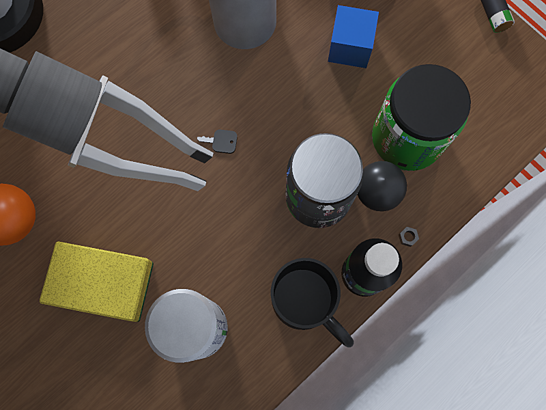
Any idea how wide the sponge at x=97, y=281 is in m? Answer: That'd be about 0.068 m.
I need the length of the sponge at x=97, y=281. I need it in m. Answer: I make the sponge at x=97, y=281 about 0.109 m.
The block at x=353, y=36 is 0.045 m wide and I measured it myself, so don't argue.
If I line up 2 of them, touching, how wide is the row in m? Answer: That comes to 0.09 m.
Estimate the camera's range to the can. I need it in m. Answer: The depth is 0.492 m.
